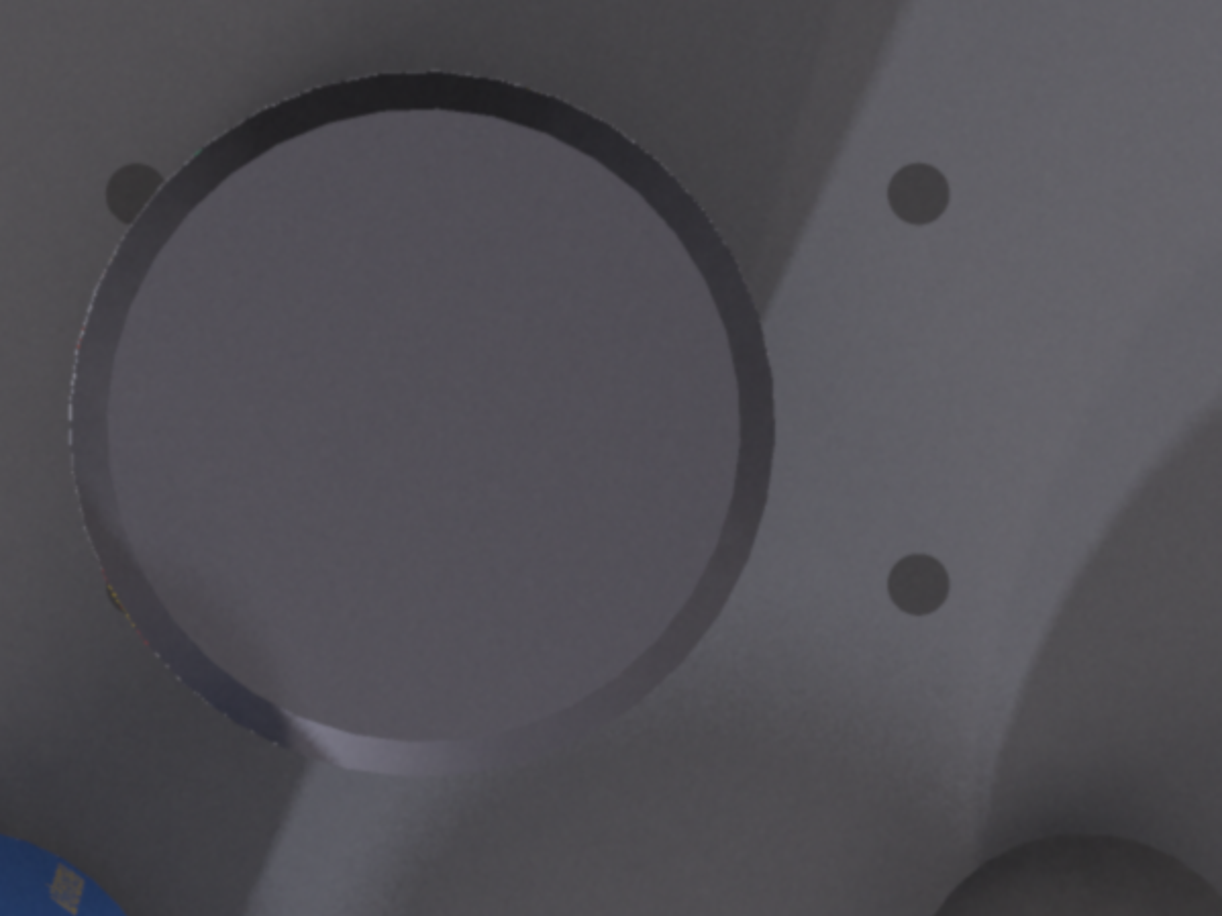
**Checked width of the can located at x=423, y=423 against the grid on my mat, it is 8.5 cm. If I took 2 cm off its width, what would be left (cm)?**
That would be 6.5 cm.

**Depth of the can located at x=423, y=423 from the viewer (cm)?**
The depth is 72.3 cm.

